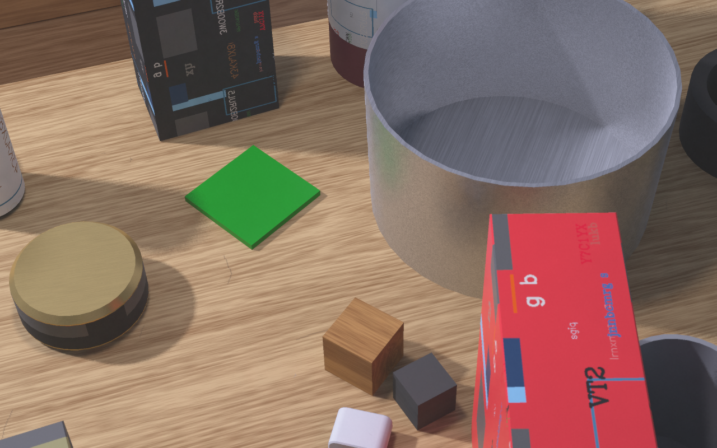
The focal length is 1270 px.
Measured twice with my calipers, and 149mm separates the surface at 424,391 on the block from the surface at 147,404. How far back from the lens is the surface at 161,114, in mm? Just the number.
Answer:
788
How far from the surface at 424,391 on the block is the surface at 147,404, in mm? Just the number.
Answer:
149
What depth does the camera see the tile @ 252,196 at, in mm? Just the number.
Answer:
767
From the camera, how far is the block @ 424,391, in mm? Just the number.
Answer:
651
